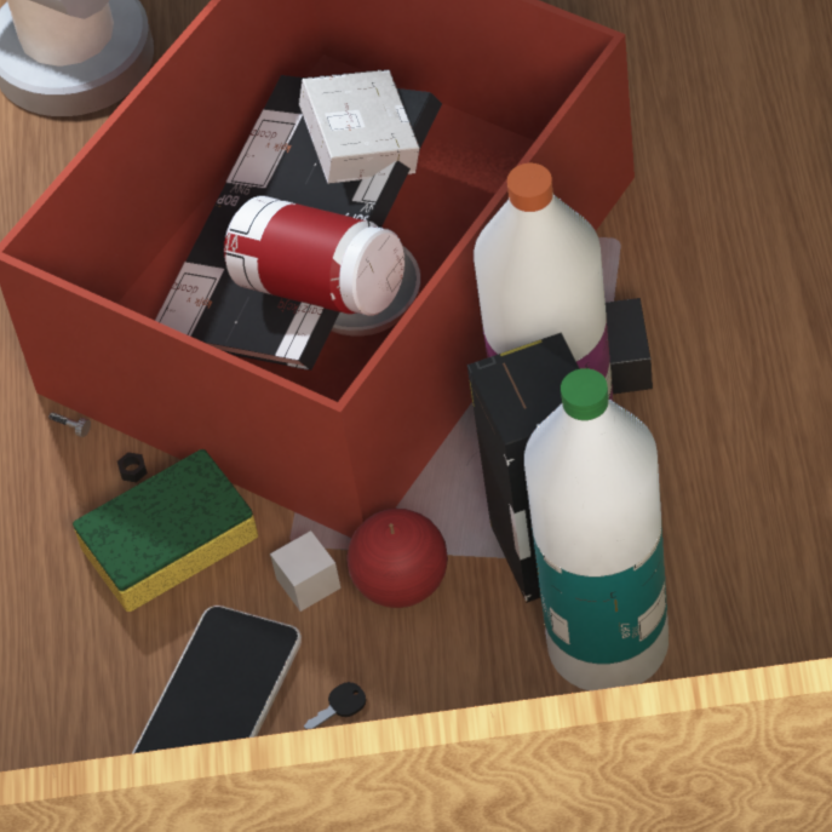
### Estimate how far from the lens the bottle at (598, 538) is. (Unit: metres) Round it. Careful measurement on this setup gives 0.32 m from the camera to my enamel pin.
2 m.

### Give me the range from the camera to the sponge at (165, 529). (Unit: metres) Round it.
2.2 m.

